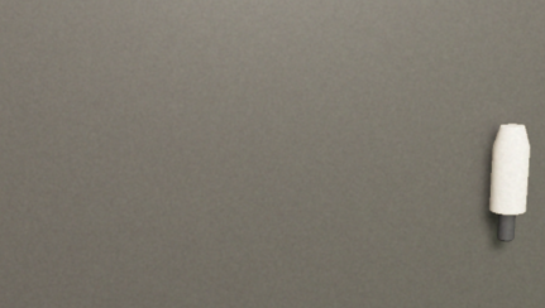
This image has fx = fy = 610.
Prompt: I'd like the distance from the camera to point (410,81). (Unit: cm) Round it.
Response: 21 cm

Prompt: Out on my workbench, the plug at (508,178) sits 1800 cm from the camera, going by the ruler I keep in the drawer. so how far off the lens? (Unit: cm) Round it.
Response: Roughly 21 cm. The 1800 cm figure must have the wrong number or unit.

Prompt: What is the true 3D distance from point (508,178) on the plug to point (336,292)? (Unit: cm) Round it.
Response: 7 cm

